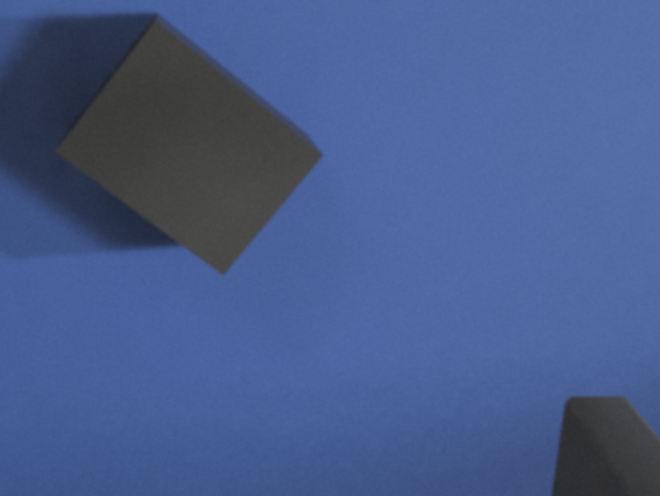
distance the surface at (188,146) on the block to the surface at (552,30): 3.9 inches
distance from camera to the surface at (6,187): 9.4 inches
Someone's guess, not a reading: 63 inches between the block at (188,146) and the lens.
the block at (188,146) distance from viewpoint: 8.5 inches
